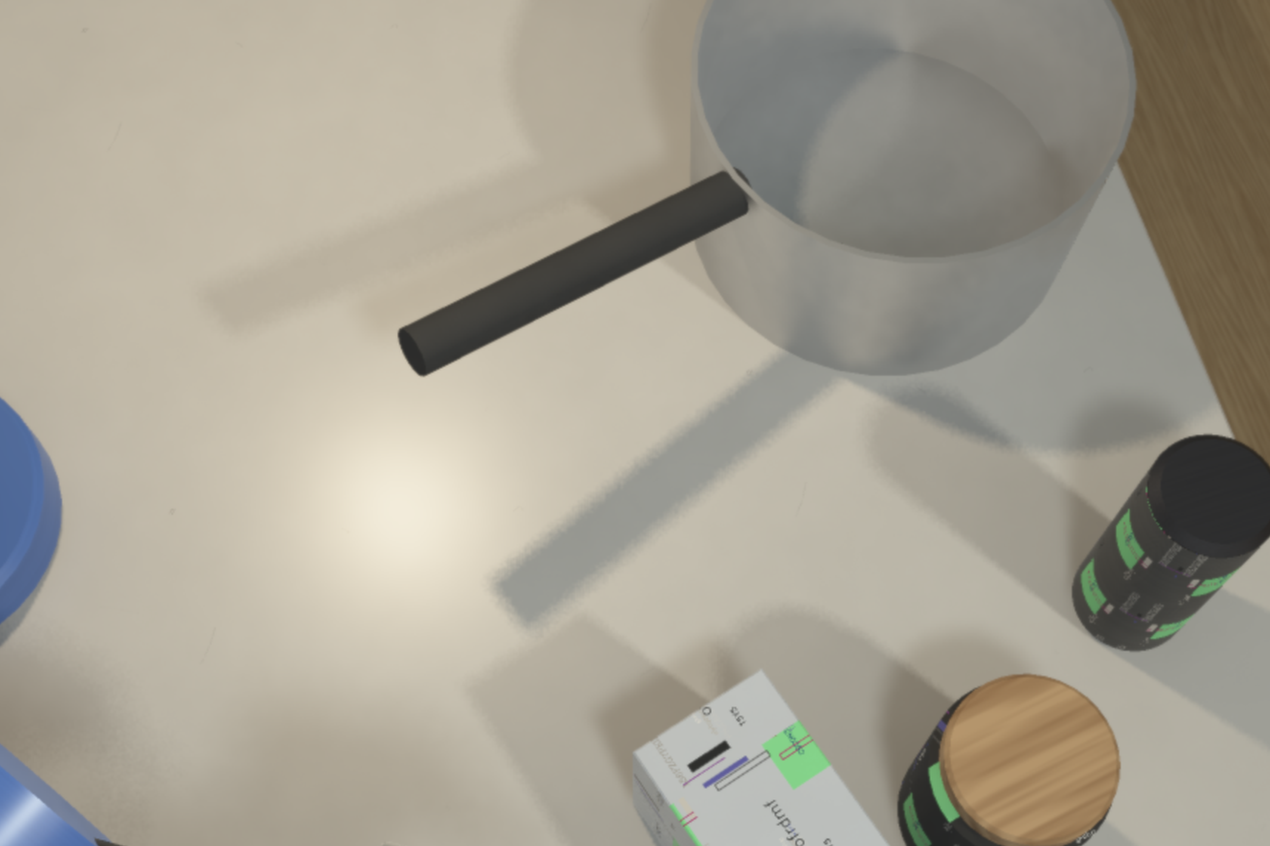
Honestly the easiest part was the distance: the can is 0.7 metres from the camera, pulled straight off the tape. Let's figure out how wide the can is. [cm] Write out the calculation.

Depth = 70.0 cm (as stated)
Opposite edges: (1129, 499), (1220, 587)
Size in pixels = √((1220 - 1129)² + (587 - 499)²) = 127 px
Focal length ≈ 1710 px
Real size = depth × size in pixels / focal length = 70.0 × 127 / 1710 = 5.2 cm
